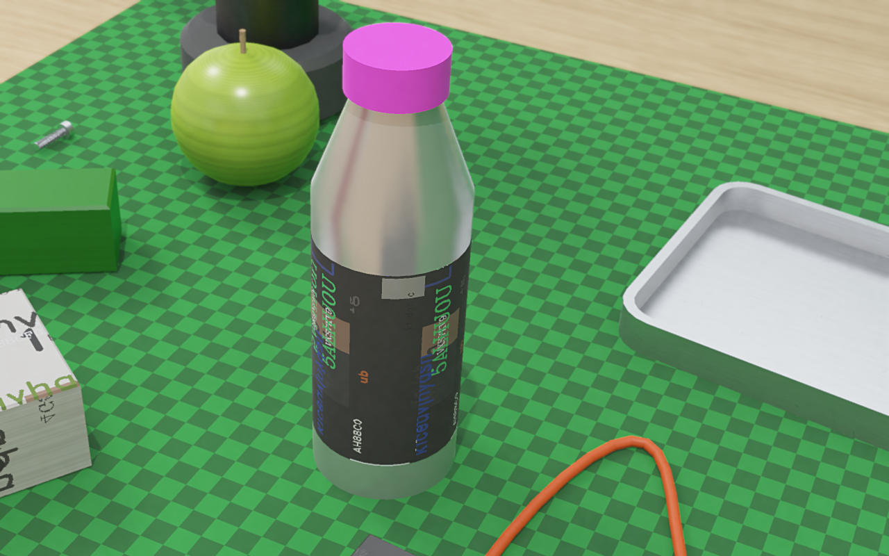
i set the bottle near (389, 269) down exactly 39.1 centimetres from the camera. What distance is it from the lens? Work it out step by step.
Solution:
Distance = 39.1 cm (given)
There's nothing to calculate: the depth is 39.1 cm.
